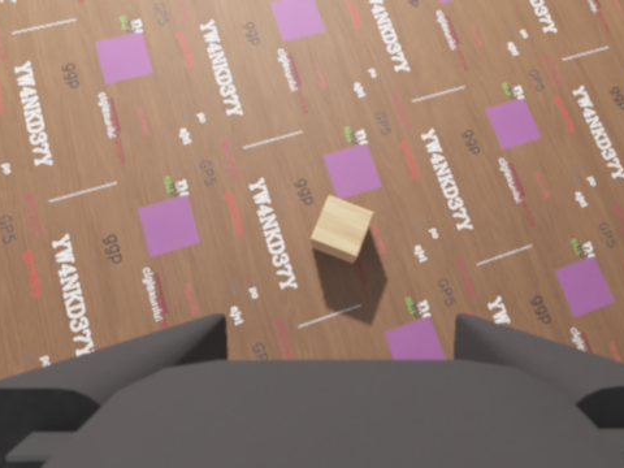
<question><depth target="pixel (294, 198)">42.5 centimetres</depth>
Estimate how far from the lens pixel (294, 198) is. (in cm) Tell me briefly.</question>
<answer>According to the information above, 42.5 centimetres.</answer>
